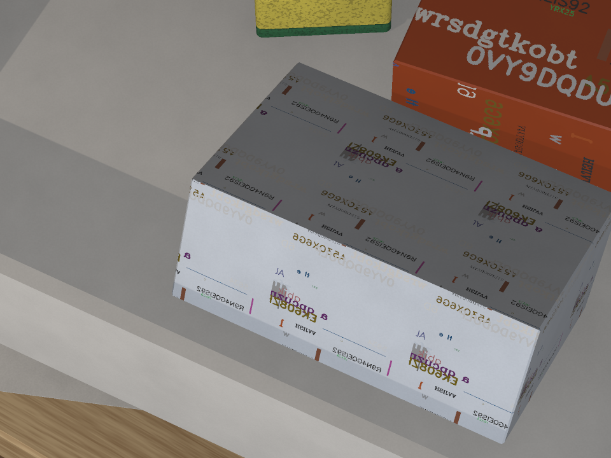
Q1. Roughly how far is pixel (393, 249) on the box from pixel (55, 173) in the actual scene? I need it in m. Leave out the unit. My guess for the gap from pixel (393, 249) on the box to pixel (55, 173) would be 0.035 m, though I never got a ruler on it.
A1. 0.205

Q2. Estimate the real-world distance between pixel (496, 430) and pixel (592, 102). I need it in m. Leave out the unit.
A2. 0.151

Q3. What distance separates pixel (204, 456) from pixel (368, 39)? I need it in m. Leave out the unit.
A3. 0.231

